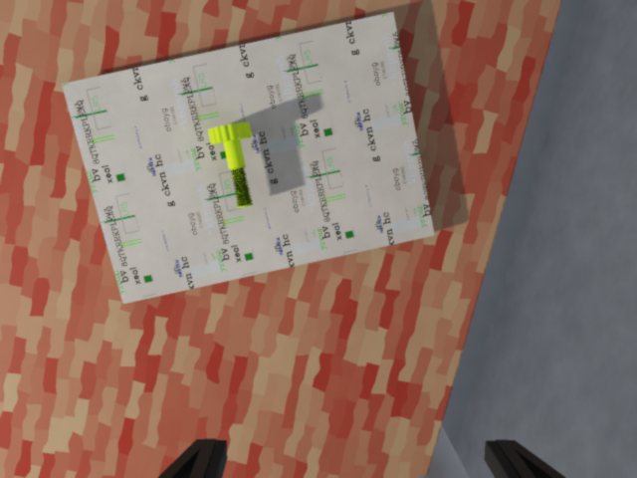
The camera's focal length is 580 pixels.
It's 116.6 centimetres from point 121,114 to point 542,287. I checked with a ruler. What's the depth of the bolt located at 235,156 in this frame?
Roughly 55.5 centimetres
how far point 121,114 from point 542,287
116.6 centimetres
